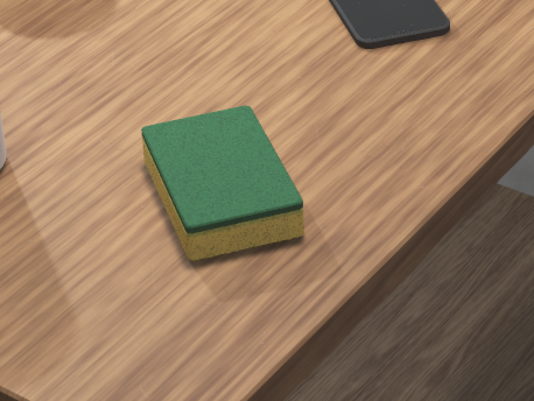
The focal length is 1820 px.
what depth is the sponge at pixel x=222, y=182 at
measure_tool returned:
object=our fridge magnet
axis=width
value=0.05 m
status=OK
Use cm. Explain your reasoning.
Actual span ~ 7.9 cm
Endpoints: (159, 195), (283, 167)
Apparent span = sqrt((283 - 159)**2 + (195 - 167)**2) = 127 px
Distance = focal length * actual span / apparent span = 1820 * 7.9 / 127 = 113.2 cm
